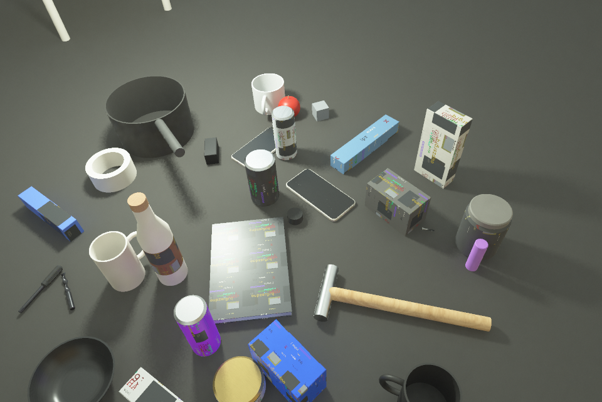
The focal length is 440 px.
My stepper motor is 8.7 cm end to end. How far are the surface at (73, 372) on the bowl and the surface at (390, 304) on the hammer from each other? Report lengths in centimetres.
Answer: 57.7
